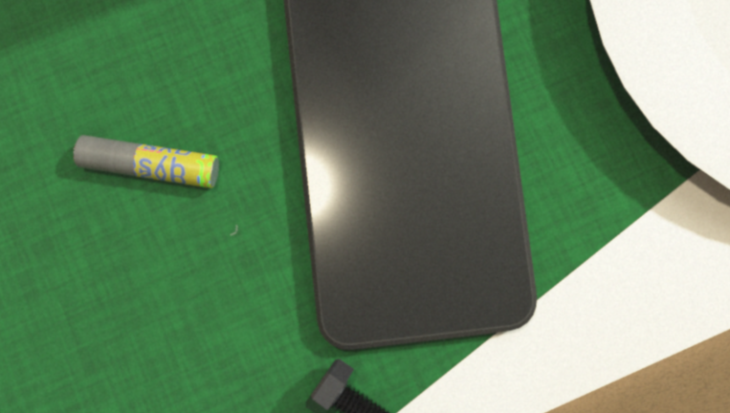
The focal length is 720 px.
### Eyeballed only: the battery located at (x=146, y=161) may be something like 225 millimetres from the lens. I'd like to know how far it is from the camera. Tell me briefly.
Approximately 228 millimetres.

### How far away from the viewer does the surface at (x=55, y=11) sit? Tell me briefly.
Roughly 244 millimetres.

